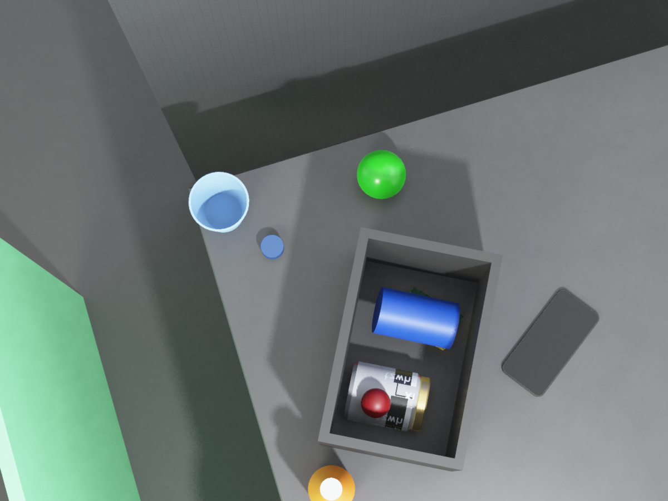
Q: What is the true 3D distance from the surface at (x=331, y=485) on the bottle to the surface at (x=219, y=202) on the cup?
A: approx. 51 cm
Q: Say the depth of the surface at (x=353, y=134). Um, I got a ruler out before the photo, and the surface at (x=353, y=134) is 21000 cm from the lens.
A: I think there's been a mix-up: it looks like 306 cm, not 21000 cm.
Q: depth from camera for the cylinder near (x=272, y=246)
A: approx. 230 cm
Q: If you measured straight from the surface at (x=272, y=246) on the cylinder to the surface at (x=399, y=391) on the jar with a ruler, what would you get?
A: approx. 30 cm
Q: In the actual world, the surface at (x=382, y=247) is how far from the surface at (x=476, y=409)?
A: approx. 31 cm
